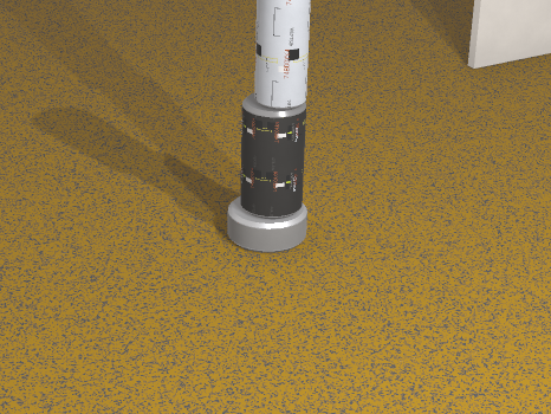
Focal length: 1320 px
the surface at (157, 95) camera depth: 178cm
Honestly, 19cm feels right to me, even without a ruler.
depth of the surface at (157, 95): 178cm
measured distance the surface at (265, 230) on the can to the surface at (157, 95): 45.9cm
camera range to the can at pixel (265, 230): 138.1cm
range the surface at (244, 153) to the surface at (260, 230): 8.2cm
